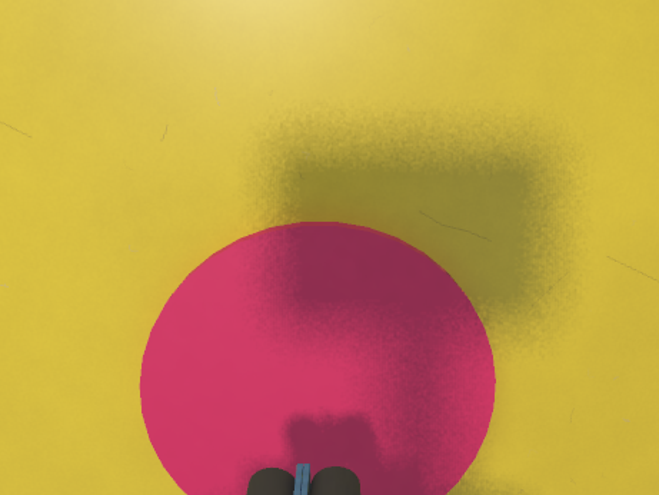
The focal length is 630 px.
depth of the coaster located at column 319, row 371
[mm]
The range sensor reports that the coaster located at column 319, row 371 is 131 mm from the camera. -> 131
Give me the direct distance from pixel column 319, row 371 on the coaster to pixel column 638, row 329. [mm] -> 69
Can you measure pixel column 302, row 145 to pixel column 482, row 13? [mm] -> 42
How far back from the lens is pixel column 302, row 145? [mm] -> 121
